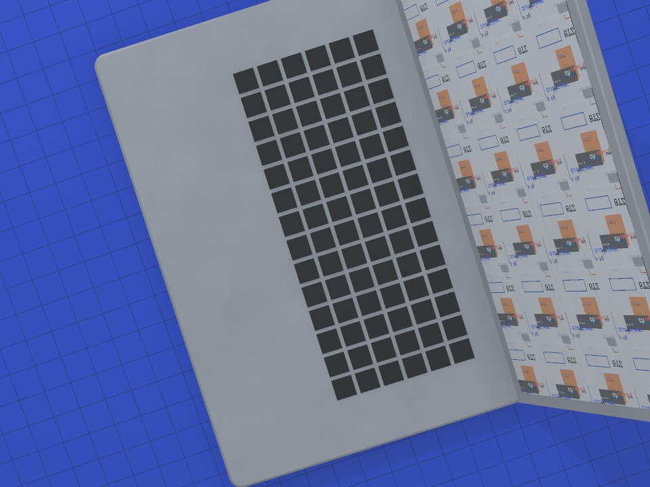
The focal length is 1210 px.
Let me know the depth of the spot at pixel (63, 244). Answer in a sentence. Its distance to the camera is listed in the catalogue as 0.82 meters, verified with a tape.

I'll go with the given 0.82 meters.

